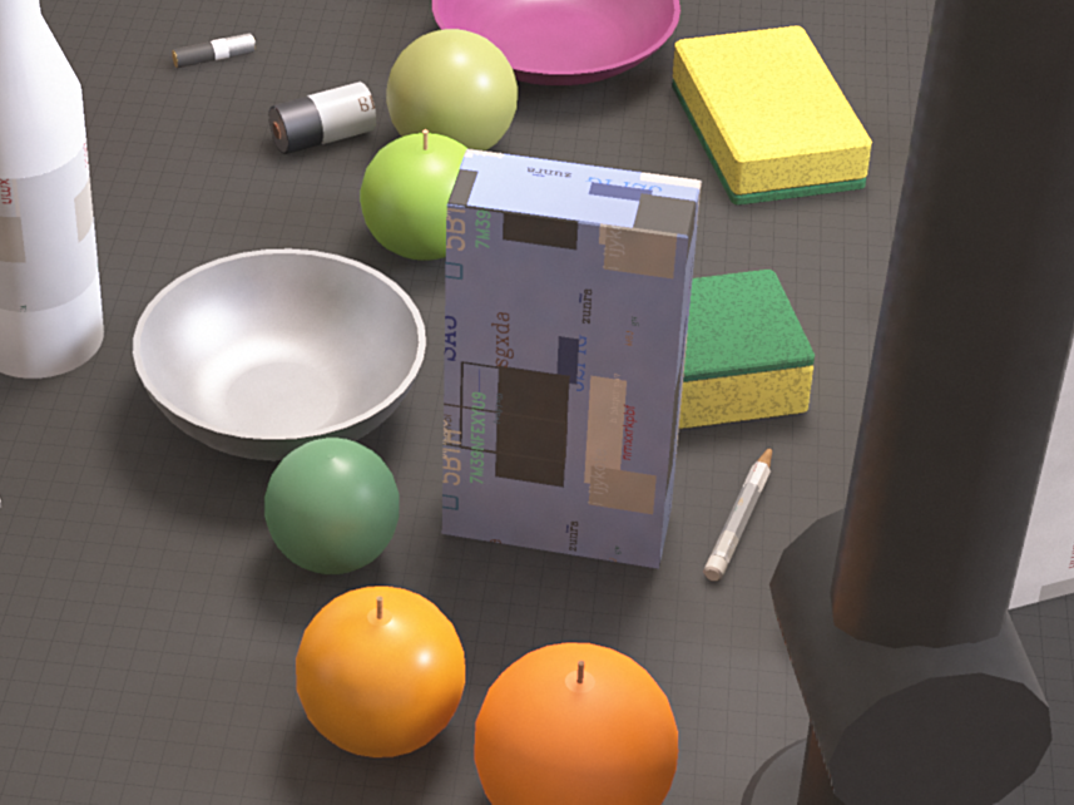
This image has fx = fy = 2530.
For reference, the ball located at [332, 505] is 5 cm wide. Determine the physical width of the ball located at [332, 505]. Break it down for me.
Actual size = 5.0 cm (as stated)
So the width is 5.0 cm.
